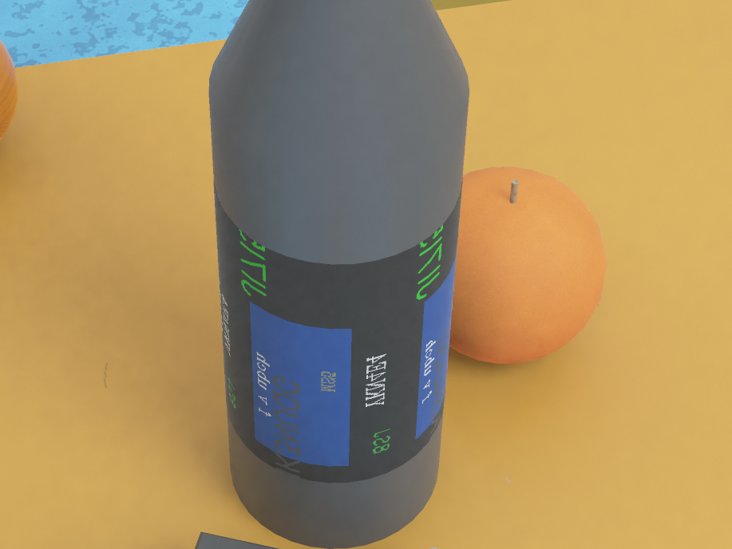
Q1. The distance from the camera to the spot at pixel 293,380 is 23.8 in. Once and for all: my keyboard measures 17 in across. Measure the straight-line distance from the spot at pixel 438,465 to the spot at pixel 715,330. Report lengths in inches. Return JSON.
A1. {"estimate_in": 5.1}

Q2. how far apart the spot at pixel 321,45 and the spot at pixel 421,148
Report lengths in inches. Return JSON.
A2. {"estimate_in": 1.7}

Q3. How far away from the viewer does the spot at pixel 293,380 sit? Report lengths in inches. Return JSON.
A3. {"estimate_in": 23.8}

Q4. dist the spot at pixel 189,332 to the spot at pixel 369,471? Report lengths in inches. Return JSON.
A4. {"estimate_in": 4.9}

